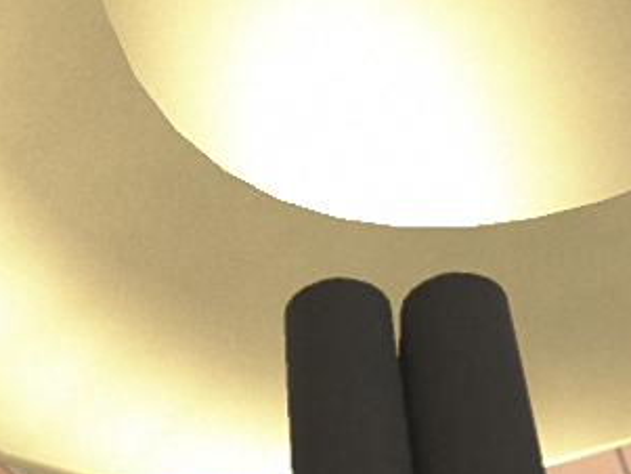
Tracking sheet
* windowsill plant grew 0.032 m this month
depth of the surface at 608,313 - 0.225 m.
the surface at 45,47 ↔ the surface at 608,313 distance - 0.12 m.
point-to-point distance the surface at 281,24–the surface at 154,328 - 0.053 m.
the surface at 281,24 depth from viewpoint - 0.16 m.
